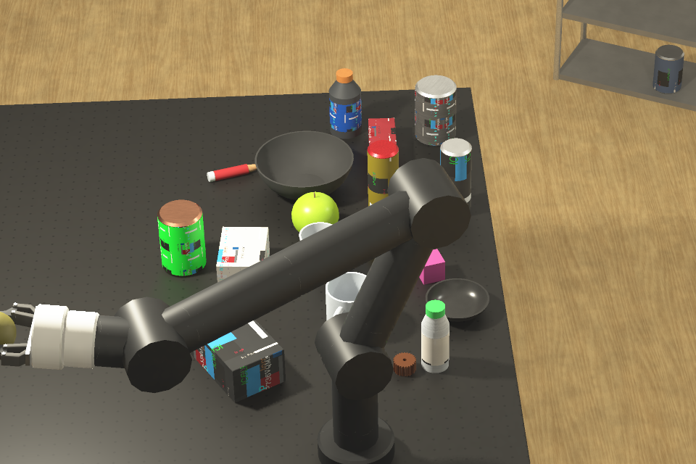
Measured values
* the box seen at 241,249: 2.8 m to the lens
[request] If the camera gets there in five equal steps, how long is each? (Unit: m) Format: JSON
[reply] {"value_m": 0.56}
